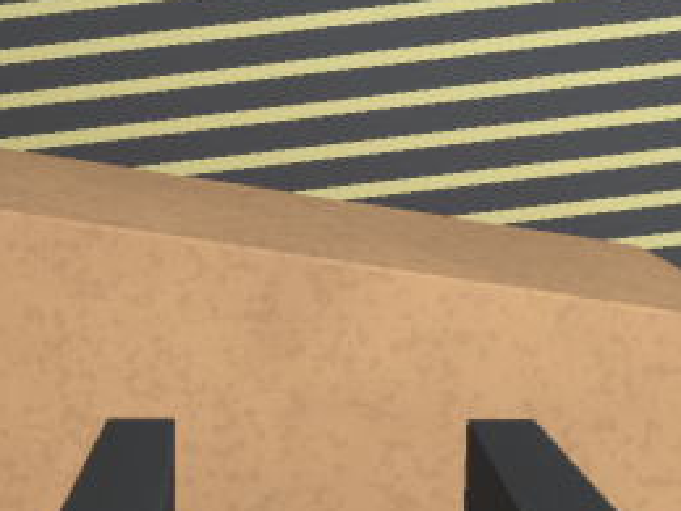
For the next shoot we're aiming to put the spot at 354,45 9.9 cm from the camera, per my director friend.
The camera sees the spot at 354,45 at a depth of 33.9 cm.
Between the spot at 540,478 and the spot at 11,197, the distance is 17.6 cm.
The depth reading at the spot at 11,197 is 25.9 cm.
